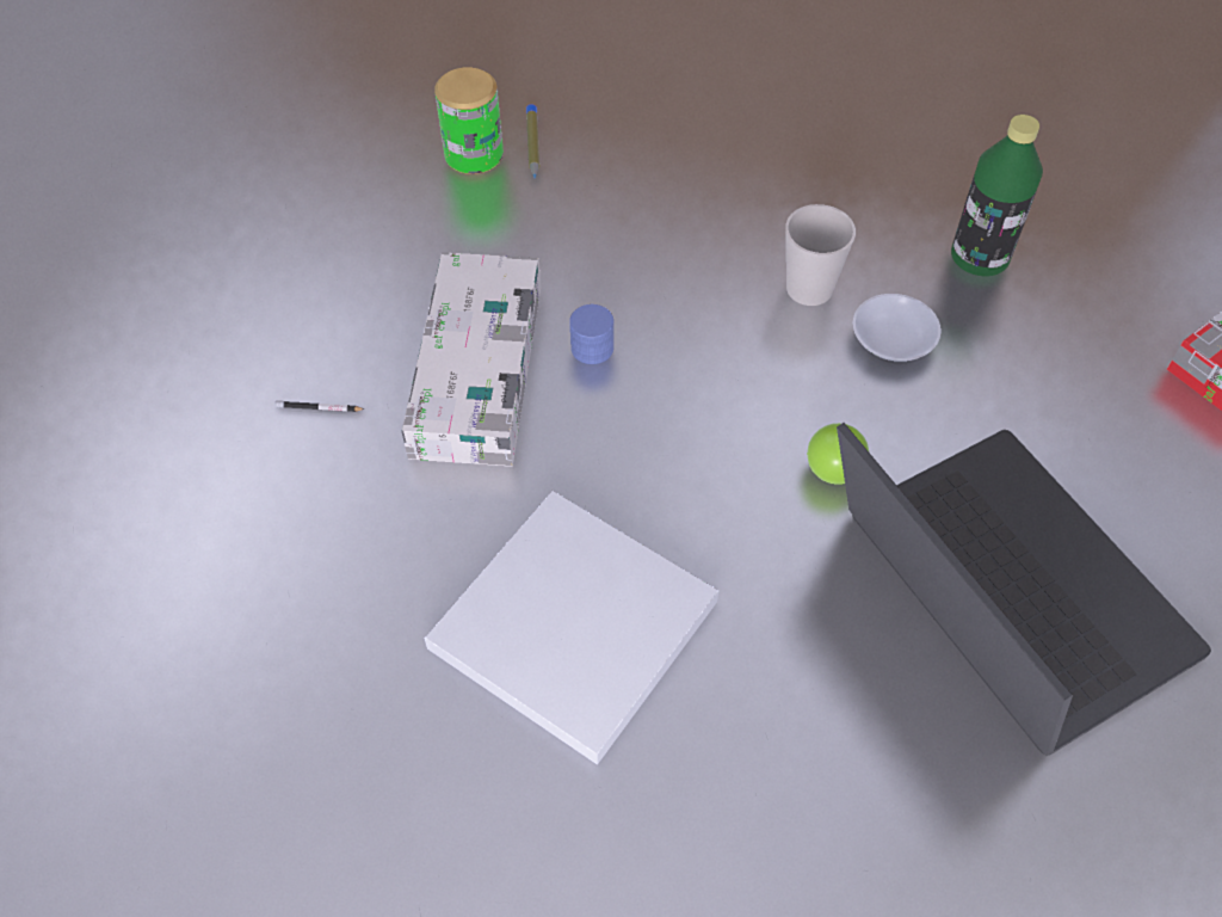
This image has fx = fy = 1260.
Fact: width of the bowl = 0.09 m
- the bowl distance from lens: 1.34 m
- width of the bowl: 0.09 m
